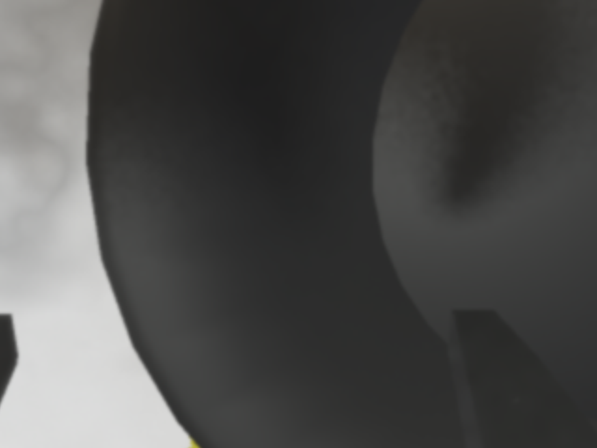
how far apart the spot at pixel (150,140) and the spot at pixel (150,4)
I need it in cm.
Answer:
1.7 centimeters.
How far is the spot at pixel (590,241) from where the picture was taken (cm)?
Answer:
14.3 centimeters.
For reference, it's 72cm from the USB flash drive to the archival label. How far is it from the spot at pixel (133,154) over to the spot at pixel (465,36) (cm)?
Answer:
4.3 centimeters.
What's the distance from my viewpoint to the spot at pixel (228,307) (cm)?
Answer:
14.2 centimeters.
